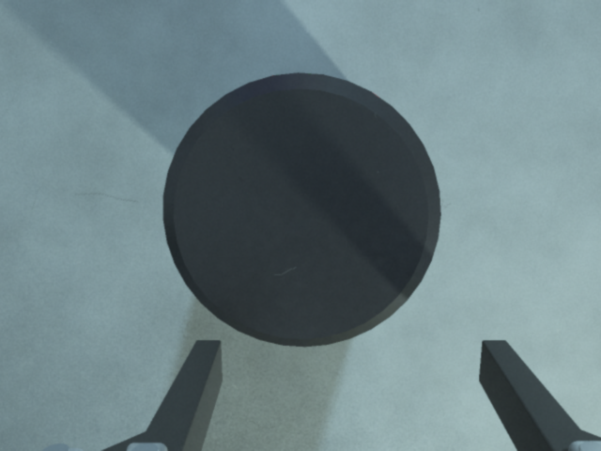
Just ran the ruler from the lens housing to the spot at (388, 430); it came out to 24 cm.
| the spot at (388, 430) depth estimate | 24 cm |
